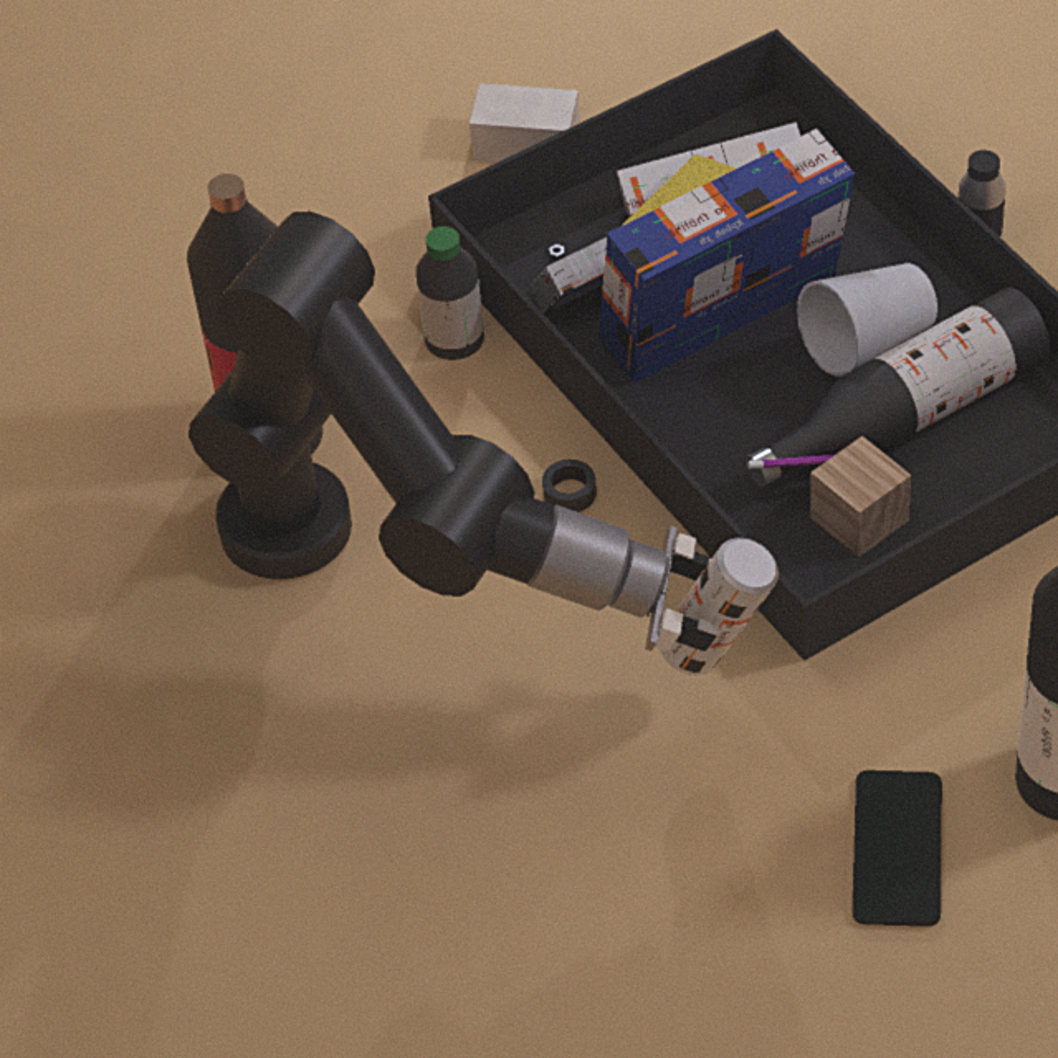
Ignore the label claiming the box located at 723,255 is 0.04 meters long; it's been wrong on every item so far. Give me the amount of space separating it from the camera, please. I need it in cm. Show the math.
Physical size ~ 25.3 cm
Endpoints: (600, 318), (850, 193)
Apparent size = sqrt((850 - 600)**2 + (318 - 193)**2) = 280 px
Focal length ~ 3080 px
Distance from the camera = focal length * physical size / apparent size = 3080 * 25.3 / 280 = 278.3 cm
